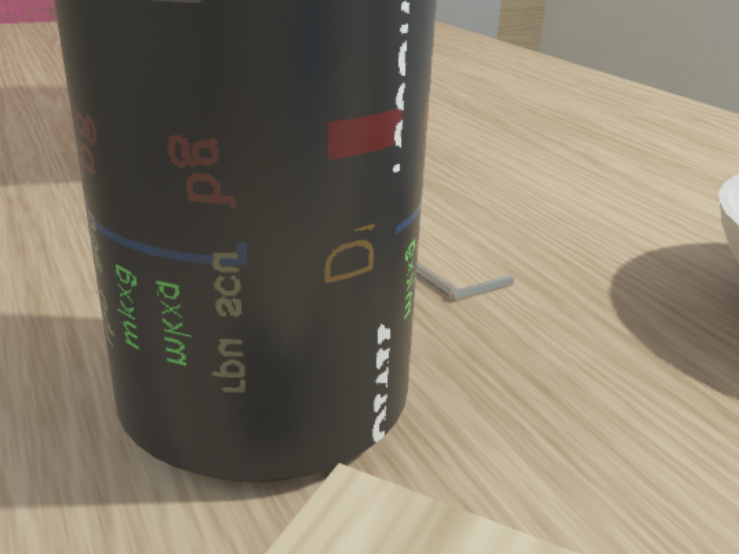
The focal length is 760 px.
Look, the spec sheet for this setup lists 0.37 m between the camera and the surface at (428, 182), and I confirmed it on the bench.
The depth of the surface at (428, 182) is 0.37 m.
